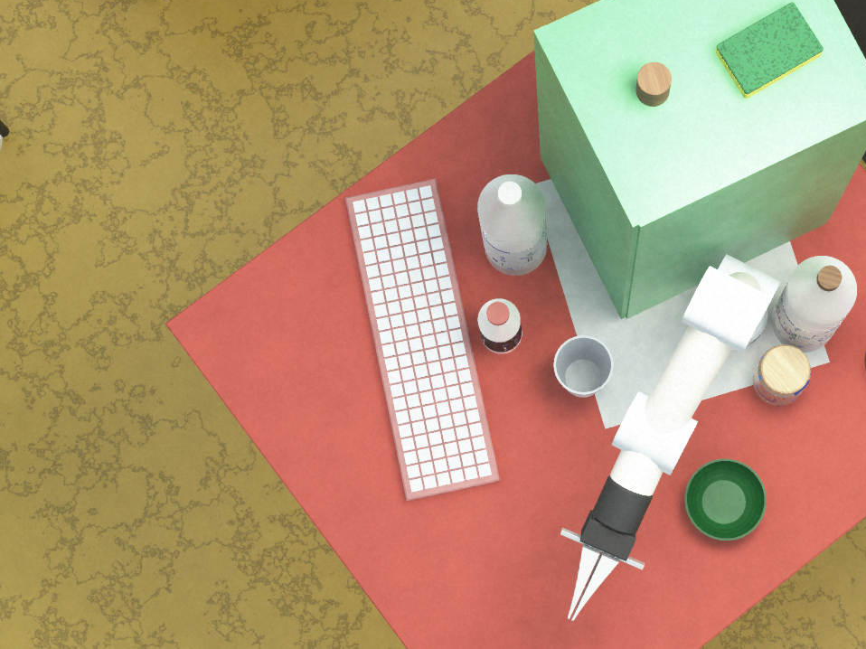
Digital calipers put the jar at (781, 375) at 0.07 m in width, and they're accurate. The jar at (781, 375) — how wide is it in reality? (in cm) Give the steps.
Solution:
Real size: about 7.0 cm (your figure)
So the width is 7.0 cm.
